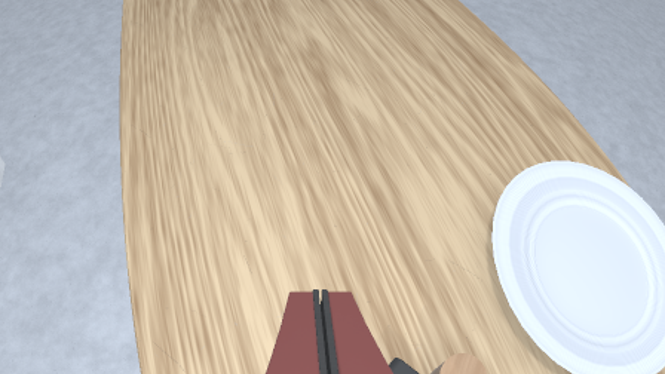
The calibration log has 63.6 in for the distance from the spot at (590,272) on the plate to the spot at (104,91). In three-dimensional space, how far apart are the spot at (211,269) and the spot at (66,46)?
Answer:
It comes to 73.5 in.
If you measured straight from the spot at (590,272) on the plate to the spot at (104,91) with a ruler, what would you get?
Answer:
63.6 in
